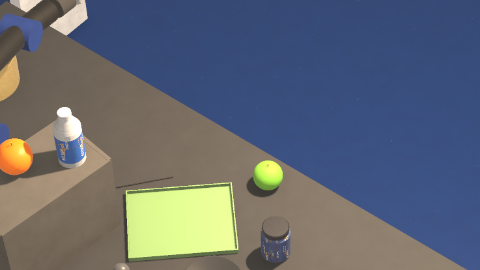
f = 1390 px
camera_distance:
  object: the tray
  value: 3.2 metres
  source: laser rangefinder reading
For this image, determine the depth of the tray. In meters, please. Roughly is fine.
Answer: It's 3.2 metres away.
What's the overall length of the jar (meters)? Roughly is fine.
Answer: 0.1 metres end to end.
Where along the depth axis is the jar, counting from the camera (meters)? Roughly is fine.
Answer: That's 3.1 metres.
